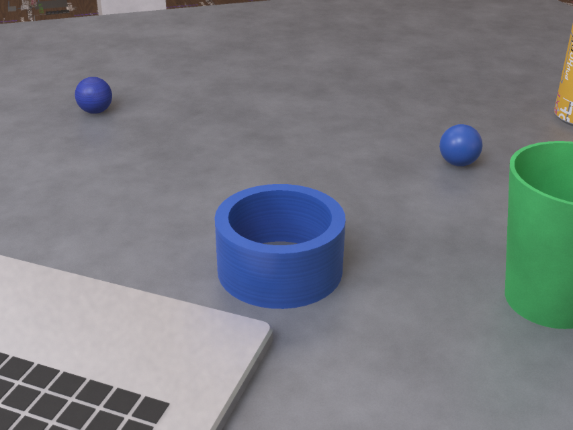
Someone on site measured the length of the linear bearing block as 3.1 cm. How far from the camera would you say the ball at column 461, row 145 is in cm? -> Roughly 68 cm
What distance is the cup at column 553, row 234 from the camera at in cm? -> Roughly 46.1 cm
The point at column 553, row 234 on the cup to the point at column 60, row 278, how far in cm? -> Roughly 34.1 cm
